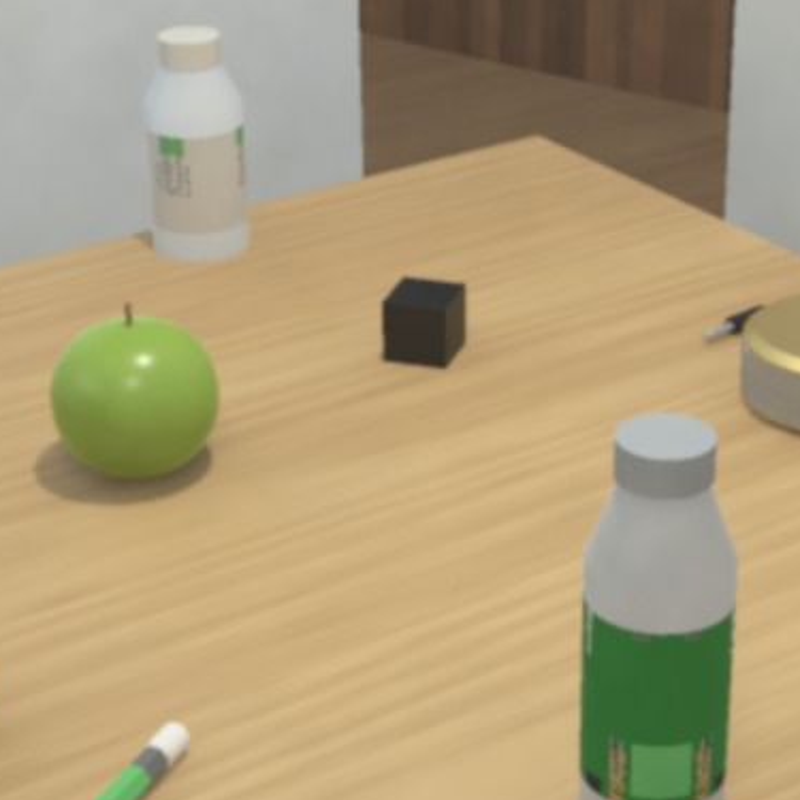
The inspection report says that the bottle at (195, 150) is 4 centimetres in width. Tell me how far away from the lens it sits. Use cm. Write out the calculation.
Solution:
Physical span = 4.0 cm (from the question)
Edges: (148, 146), (244, 141)
Span in the image = √((244 - 148)² + (146 - 141)²) = 96 px
Focal length ≈ 2210 px
Depth = focal length × physical span / span in the image = 2210 × 4.0 / 96 = 92.1 cm
